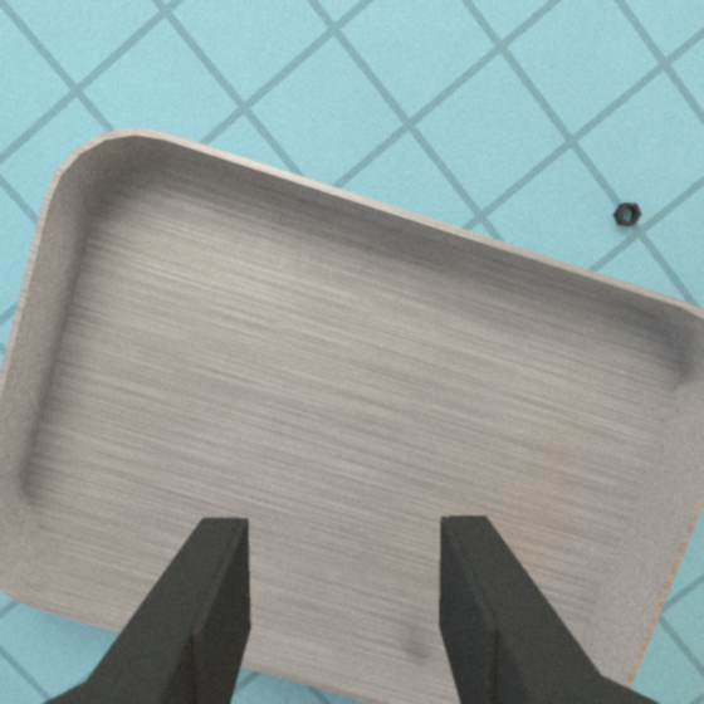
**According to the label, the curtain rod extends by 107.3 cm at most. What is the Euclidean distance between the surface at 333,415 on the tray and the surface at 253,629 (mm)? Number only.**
103

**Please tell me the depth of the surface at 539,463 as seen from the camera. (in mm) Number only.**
266

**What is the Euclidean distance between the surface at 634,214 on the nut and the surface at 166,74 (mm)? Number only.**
216

